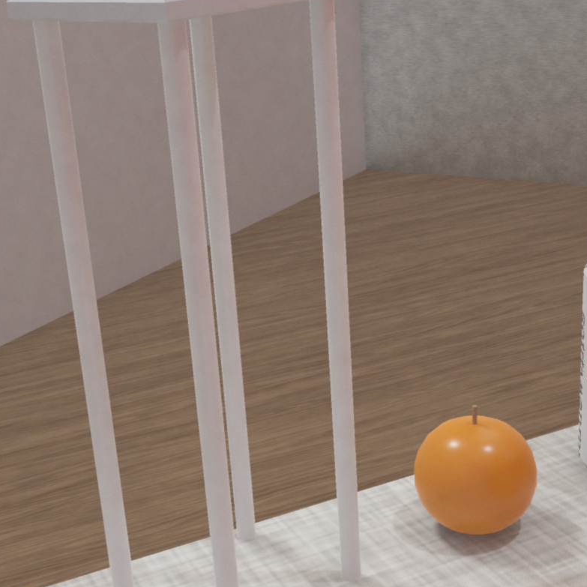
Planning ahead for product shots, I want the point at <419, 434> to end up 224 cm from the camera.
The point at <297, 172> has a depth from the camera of 407 cm.
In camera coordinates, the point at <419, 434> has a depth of 226 cm.
